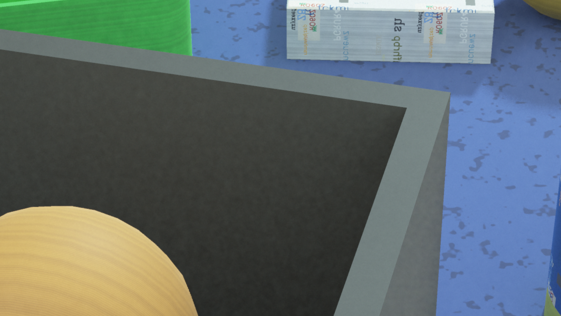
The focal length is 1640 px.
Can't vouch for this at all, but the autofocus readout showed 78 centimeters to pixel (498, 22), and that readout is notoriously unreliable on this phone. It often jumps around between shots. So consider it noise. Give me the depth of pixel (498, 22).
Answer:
77.8 centimeters
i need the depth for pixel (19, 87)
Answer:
54.9 centimeters
